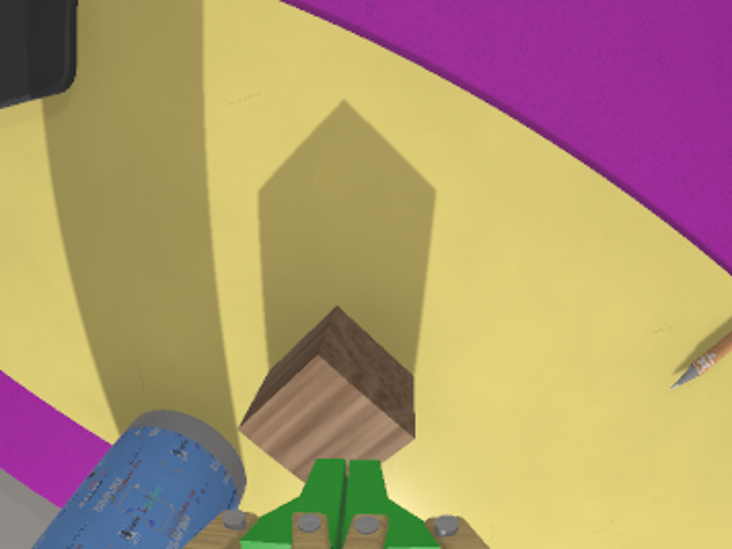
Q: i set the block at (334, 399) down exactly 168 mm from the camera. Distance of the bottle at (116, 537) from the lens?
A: 150 mm.
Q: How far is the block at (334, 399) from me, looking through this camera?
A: 168 mm.
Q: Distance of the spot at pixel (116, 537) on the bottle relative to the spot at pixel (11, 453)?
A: 198 mm.
